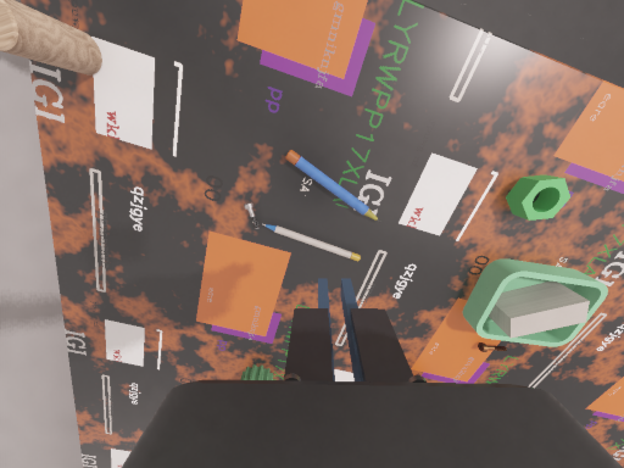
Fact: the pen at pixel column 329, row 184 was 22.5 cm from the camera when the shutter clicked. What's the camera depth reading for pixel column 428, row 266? 27.1 cm.
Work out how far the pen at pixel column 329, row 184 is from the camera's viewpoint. 22.5 cm.
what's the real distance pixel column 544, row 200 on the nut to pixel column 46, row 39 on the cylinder 42.4 cm.
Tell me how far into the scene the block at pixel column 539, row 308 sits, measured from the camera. 24.9 cm.
